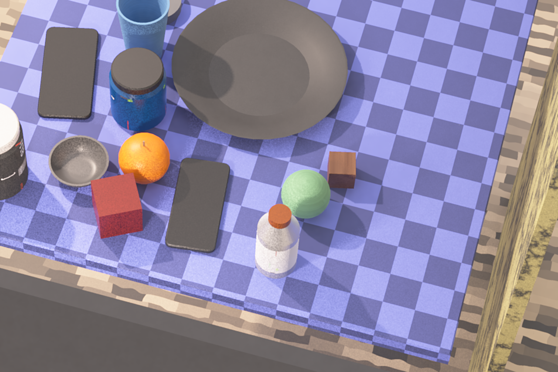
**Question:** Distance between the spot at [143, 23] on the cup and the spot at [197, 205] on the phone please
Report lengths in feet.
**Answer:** ~0.9 feet

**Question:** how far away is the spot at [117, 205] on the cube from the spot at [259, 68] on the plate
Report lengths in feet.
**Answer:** ~1.1 feet

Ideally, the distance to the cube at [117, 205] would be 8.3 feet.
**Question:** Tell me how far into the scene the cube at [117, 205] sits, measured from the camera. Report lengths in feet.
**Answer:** ~7.7 feet

